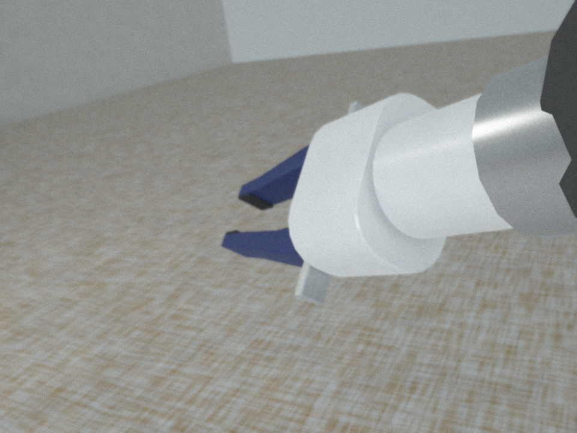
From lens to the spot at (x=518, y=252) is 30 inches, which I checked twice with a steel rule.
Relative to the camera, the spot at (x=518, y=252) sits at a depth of 30 inches.
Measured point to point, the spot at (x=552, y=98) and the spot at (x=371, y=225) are 2.8 inches apart.
